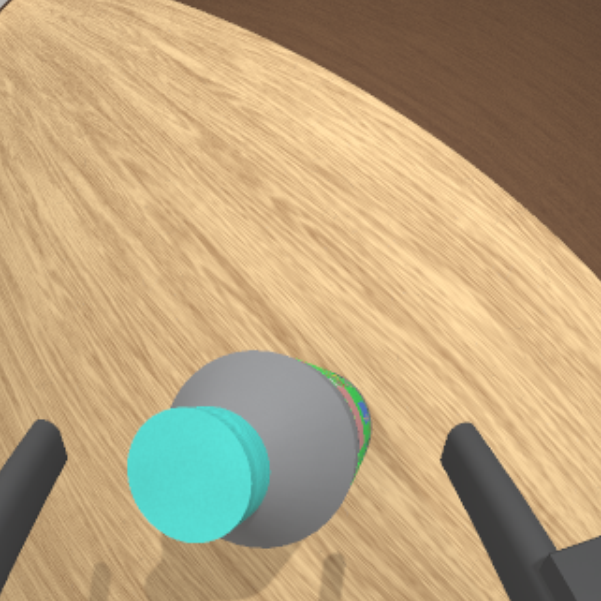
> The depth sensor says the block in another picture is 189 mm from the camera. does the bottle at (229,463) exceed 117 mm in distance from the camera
no
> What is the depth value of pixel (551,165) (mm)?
approximately 1126 mm
